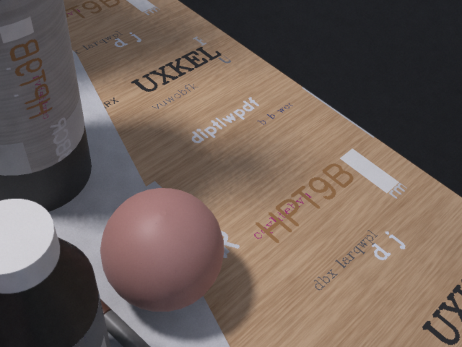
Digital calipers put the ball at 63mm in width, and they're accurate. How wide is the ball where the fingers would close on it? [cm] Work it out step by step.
Real span ≈ 6.3 cm, as given
No estimate is needed, so the answer is 6.3 cm.
